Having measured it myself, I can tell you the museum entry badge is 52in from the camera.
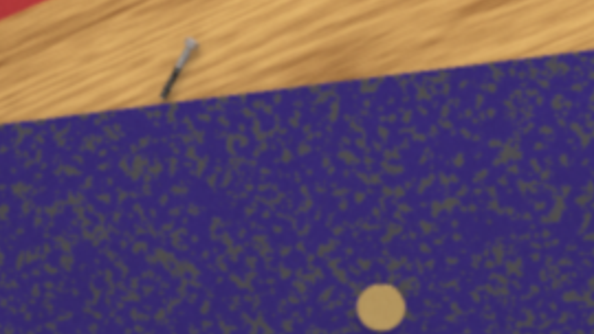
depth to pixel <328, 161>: 16.1in.
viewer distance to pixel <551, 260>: 16in.
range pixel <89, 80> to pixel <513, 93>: 7.7in.
